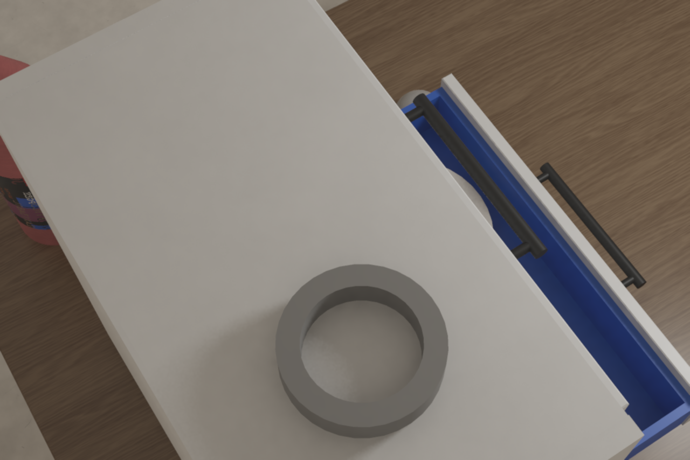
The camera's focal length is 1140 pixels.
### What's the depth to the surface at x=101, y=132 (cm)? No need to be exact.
79

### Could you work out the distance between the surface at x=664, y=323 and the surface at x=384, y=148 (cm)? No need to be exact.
56

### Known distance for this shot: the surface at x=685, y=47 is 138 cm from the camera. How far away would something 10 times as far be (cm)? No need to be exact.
1380

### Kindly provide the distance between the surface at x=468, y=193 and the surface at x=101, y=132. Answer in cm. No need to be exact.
46

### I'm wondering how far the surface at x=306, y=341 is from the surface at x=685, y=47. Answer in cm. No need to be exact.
84

